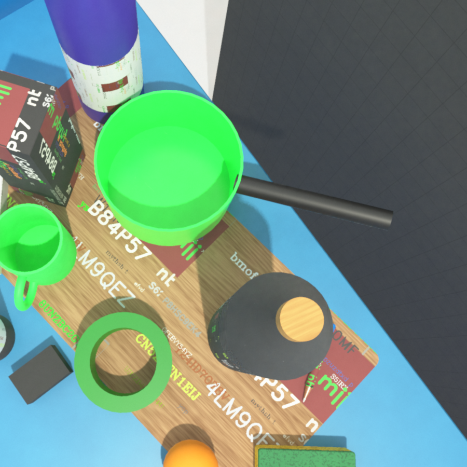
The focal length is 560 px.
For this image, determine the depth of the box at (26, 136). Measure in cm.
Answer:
The distance from the camera to the box at (26, 136) is 53.4 cm.
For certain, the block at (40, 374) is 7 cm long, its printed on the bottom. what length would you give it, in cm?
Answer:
The longest visible dimension of the block at (40, 374) is 7 cm.
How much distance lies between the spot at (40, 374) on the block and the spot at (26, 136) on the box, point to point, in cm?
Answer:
Taking depth into account, the spot at (40, 374) on the block and the spot at (26, 136) on the box are 30.9 cm apart.
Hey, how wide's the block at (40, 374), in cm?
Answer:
Edge to edge, the block at (40, 374) spans 4.5 cm.
